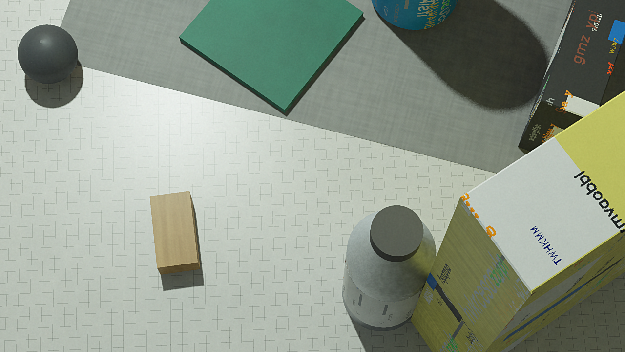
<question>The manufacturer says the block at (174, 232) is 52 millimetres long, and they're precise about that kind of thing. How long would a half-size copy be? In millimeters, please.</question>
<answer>26 millimetres</answer>
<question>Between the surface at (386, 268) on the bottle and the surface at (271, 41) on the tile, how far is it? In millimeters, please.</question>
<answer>around 237 millimetres</answer>
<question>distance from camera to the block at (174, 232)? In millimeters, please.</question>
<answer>around 744 millimetres</answer>
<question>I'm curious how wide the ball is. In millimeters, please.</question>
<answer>around 40 millimetres</answer>
